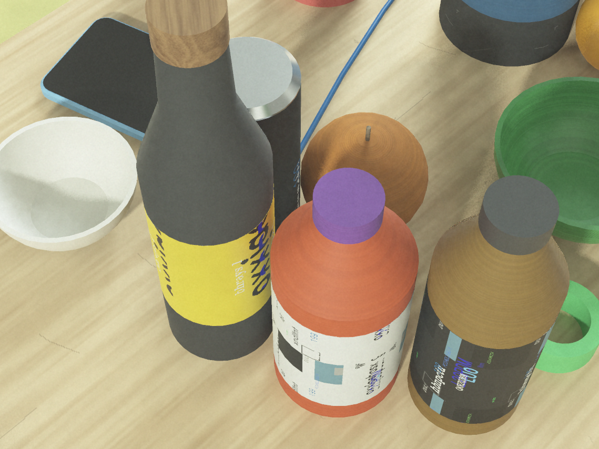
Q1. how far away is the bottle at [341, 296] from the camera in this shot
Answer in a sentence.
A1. The bottle at [341, 296] is at a depth of 44.1 centimeters.

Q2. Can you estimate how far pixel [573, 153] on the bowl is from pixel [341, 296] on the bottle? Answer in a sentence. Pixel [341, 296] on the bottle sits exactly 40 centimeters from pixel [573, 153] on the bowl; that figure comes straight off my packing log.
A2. In the real scene, pixel [341, 296] on the bottle and pixel [573, 153] on the bowl are separated by 40 centimeters, point to point.

